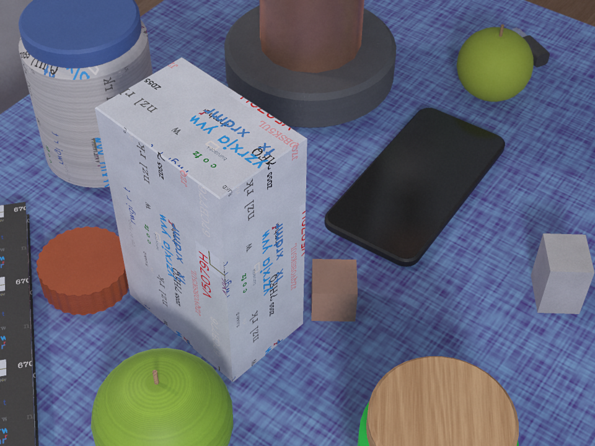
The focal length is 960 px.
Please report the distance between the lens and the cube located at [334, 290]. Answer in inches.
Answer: 24
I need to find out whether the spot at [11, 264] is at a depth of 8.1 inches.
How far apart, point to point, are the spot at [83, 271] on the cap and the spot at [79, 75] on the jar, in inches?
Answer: 5.1
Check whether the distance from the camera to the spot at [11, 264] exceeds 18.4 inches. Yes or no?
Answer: yes
